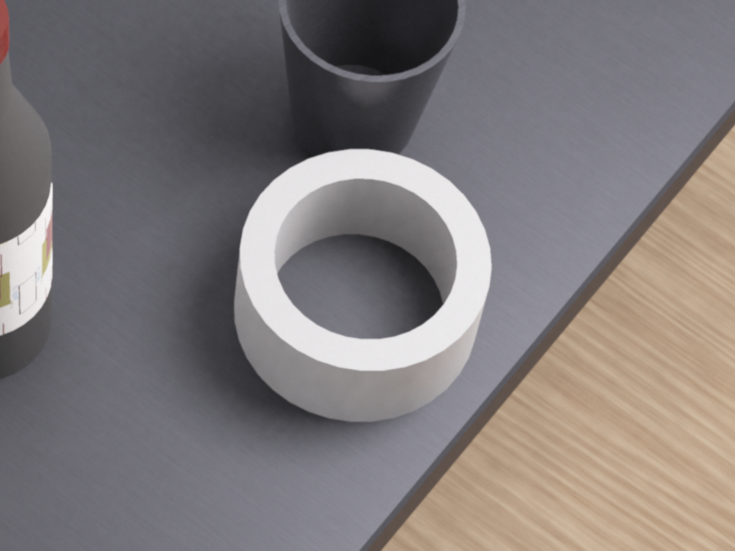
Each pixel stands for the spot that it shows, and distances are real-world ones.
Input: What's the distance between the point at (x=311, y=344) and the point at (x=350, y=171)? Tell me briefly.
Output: About 0.3 ft, straight-line.
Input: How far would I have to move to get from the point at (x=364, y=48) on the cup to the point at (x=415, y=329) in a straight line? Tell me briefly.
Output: I'd say 0.5 ft.
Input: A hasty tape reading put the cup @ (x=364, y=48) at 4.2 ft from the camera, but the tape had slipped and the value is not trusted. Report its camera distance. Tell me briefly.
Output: Approximately 4.3 ft.
